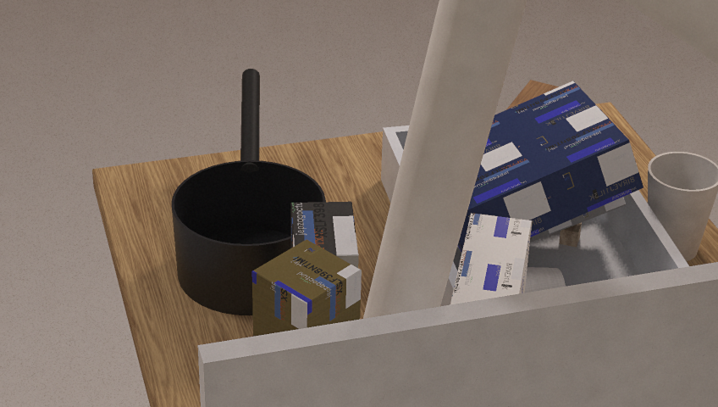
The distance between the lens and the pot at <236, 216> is 176 cm.
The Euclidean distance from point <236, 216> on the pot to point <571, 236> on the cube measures 39 cm.
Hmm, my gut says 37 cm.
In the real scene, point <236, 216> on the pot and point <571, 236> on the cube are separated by 39 cm, point to point.
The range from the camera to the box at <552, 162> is 159 cm.
